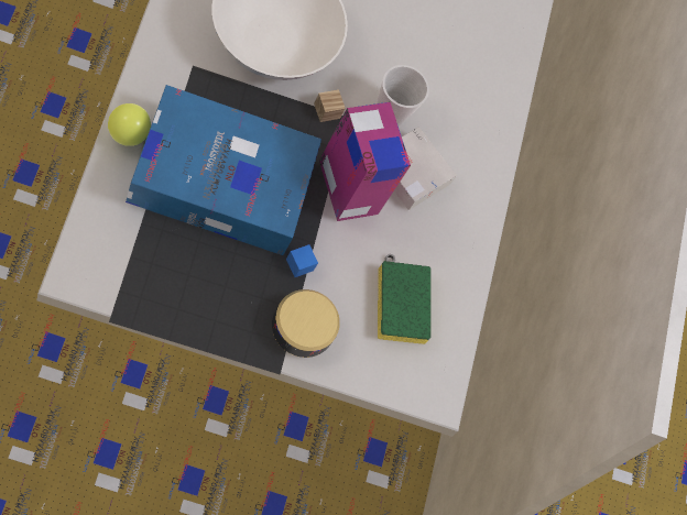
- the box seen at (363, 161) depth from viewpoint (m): 1.8
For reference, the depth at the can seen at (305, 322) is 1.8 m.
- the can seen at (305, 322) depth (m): 1.8
